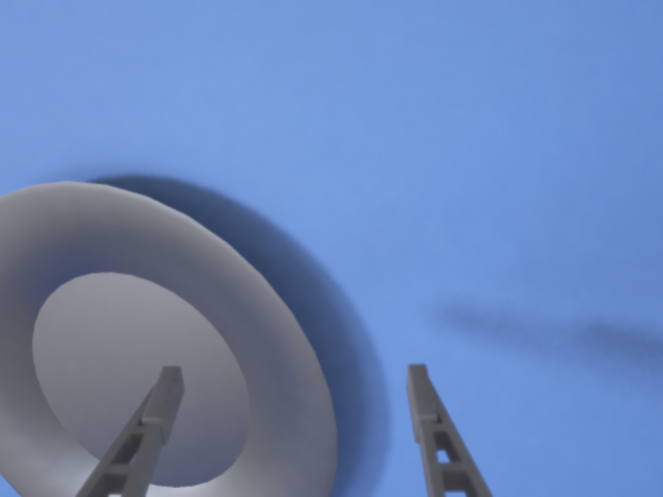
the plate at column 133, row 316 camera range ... 242mm
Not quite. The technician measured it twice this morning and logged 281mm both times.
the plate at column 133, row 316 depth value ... 281mm
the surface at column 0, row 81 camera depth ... 262mm
